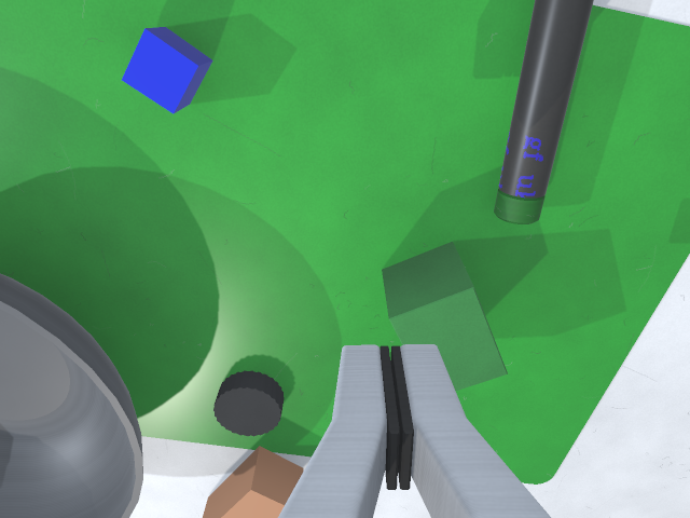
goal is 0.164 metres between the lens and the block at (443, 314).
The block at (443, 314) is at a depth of 0.159 metres.
